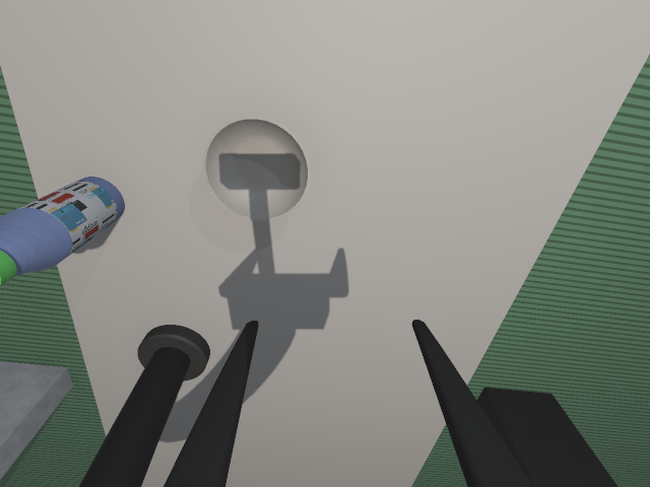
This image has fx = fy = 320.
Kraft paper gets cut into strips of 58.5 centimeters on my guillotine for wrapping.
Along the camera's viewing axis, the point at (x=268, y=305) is 41.2 centimeters out.
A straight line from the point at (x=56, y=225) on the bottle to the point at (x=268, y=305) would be 23 centimeters long.
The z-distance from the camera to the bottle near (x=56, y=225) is 25.7 centimeters.
